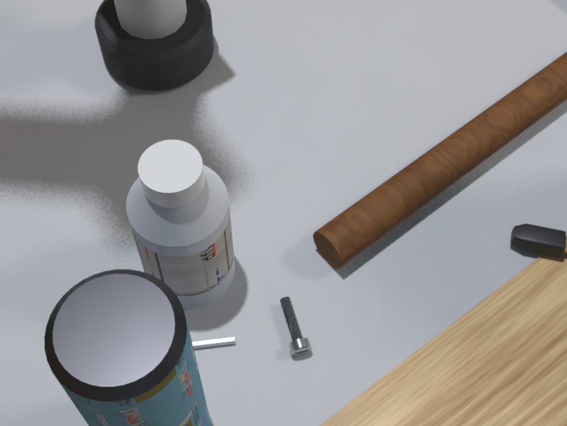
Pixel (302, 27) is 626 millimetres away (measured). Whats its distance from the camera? 626 millimetres
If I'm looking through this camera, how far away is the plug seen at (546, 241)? 510 millimetres
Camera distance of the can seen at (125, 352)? 326 millimetres
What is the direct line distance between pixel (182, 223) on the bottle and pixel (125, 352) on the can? 113 millimetres
